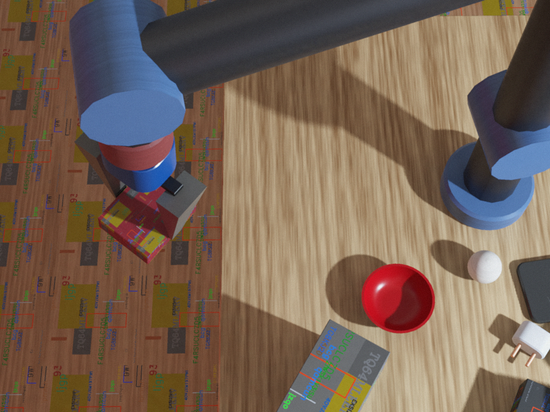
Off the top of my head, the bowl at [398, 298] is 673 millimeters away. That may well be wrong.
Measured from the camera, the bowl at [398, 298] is 1052 millimeters away.
